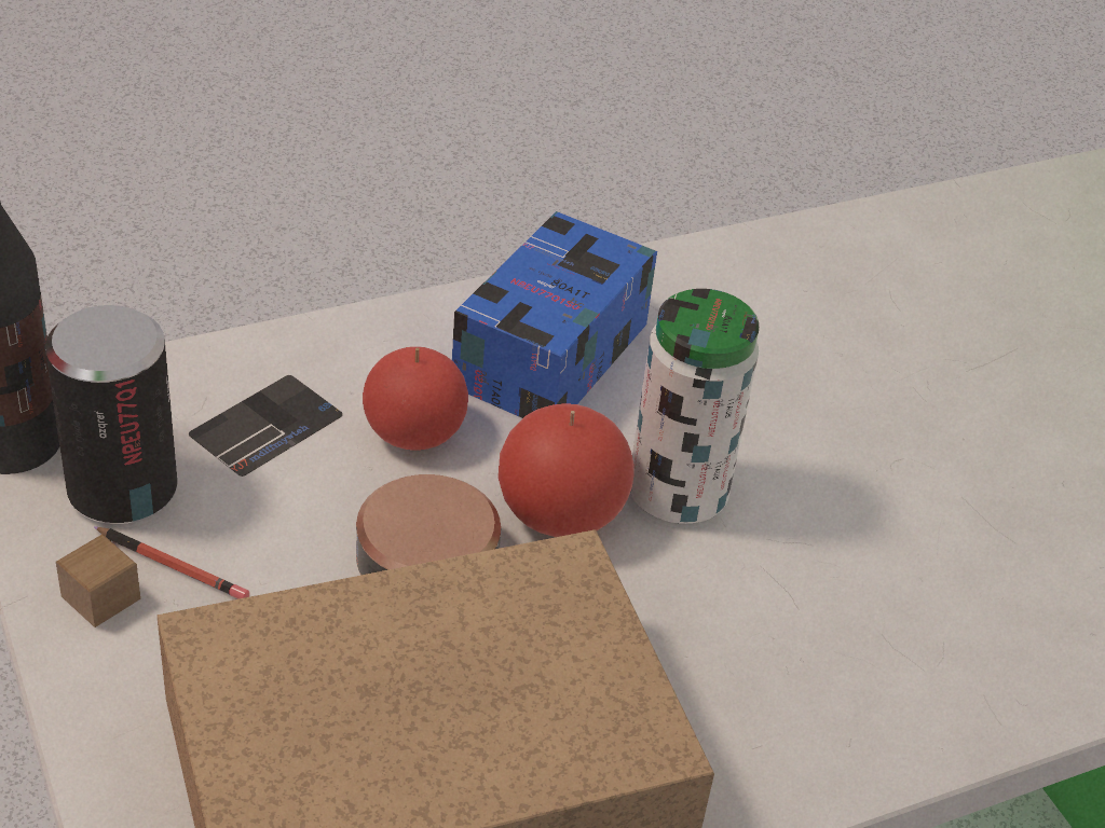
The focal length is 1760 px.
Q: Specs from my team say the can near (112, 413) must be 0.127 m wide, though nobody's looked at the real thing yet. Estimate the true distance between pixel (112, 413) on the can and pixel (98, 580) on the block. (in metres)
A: 0.094
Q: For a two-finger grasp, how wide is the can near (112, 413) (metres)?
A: 0.064
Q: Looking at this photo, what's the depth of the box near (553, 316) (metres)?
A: 1.132
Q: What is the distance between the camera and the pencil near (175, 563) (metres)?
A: 1.029
